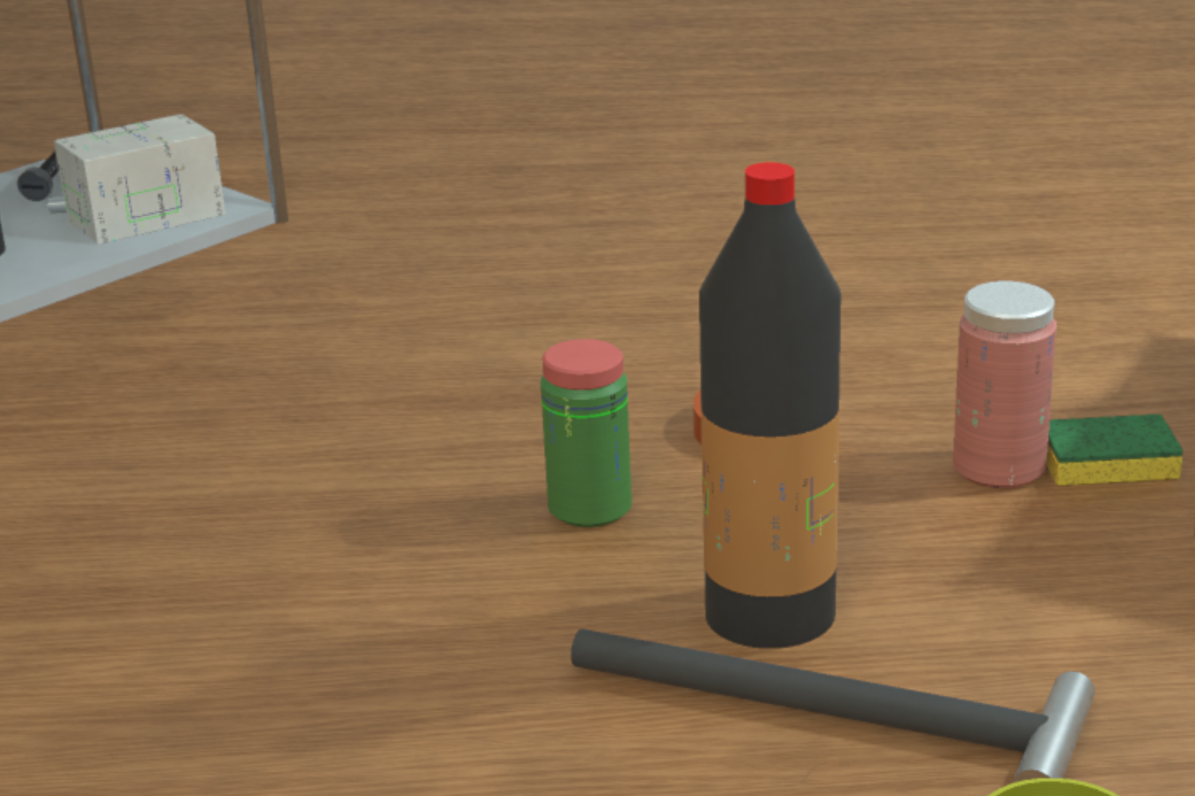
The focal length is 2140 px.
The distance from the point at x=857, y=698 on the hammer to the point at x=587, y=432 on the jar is 1 foot.
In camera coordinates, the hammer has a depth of 4 feet.
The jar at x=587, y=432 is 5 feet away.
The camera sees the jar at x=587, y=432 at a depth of 5 feet.
